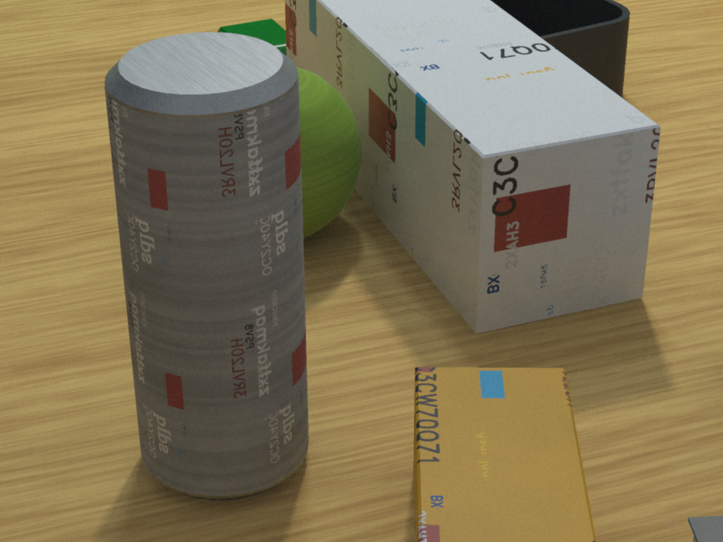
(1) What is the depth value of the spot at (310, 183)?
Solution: Depth: 55.3 centimeters.
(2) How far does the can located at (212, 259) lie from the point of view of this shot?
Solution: 40.3 centimeters from the camera.
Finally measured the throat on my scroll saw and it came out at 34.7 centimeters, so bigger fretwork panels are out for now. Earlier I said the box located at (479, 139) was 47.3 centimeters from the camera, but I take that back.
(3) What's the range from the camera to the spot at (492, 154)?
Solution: 49.6 centimeters from the camera.
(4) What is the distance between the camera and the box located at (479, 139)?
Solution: The box located at (479, 139) sits about 50.6 centimeters away.
